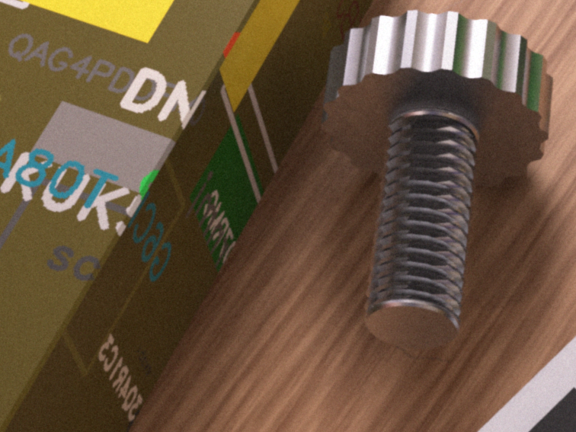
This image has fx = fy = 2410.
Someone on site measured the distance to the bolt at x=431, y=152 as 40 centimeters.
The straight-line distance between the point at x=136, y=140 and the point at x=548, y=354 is 7.9 centimeters.
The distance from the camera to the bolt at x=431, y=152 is 40 centimeters.
